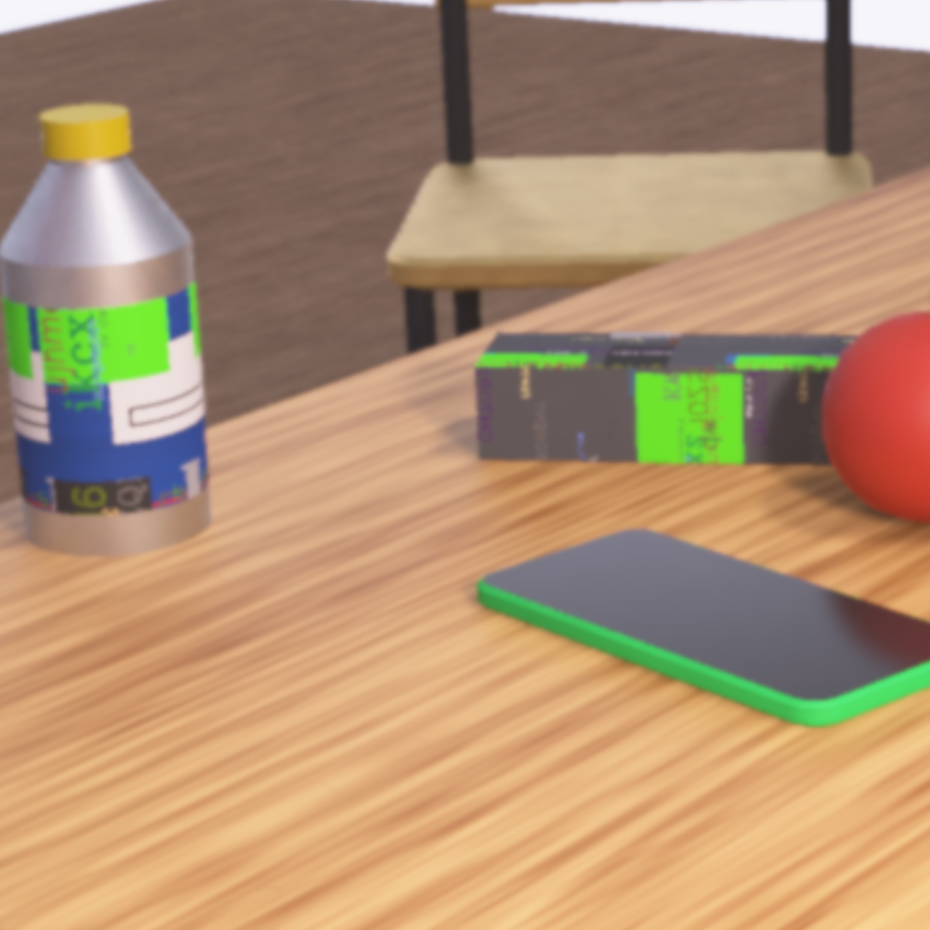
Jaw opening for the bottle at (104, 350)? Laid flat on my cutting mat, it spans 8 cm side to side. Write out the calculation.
Actual span = 8.0 cm (from the question)
So the width is 8.0 cm.
